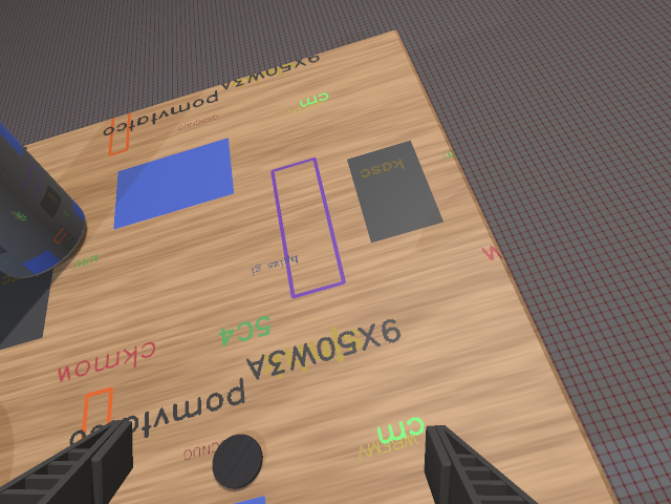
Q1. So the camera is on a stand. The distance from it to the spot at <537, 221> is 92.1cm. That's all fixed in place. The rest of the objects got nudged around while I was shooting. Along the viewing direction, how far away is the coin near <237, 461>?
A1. approx. 15.4cm

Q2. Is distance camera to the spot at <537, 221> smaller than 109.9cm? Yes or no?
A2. yes

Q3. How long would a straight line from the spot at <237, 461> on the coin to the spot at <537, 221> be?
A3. approx. 85.8cm

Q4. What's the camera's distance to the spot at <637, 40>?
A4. approx. 111.4cm

